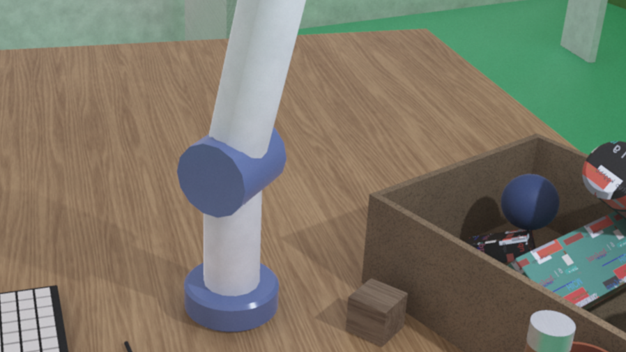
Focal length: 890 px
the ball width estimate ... 7 cm
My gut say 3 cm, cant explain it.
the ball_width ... 7 cm
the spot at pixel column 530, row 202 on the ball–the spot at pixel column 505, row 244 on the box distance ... 6 cm
